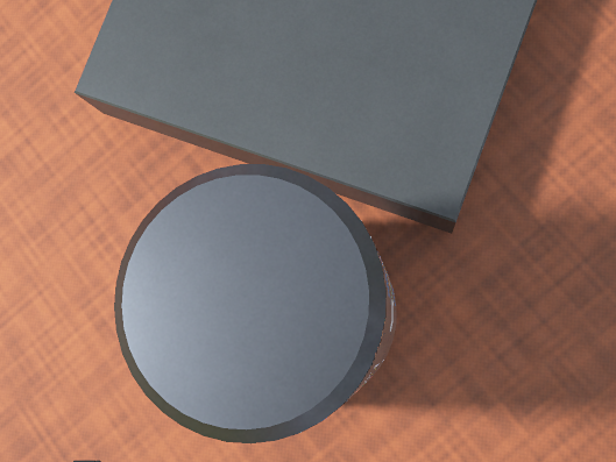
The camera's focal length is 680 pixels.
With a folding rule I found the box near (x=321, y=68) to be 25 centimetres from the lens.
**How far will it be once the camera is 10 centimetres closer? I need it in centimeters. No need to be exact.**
15 centimetres

